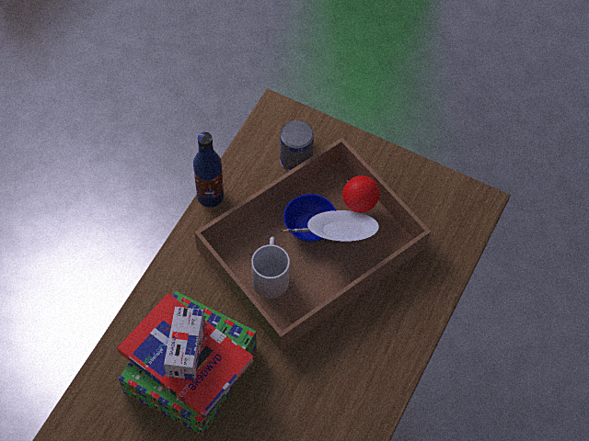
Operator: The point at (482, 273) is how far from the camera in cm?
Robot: 321 centimeters
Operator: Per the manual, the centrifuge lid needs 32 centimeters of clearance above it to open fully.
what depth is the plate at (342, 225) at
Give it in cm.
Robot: 226 centimeters
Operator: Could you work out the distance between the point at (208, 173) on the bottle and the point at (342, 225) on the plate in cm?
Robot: 31 centimeters
